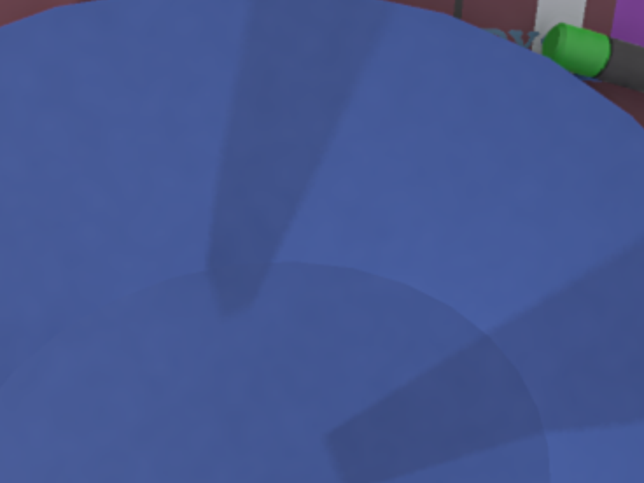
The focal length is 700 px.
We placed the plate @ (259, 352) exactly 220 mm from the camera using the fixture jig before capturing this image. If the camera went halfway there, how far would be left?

110 mm

